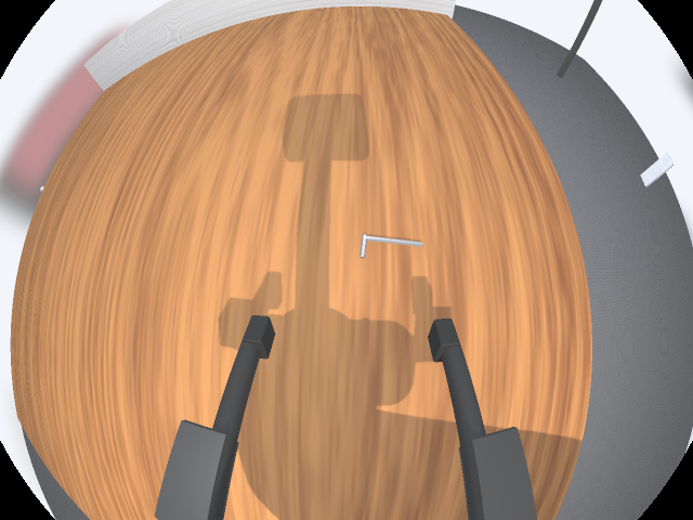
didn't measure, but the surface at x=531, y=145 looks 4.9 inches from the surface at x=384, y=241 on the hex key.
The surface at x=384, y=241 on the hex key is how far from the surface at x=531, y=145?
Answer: 7.2 inches.
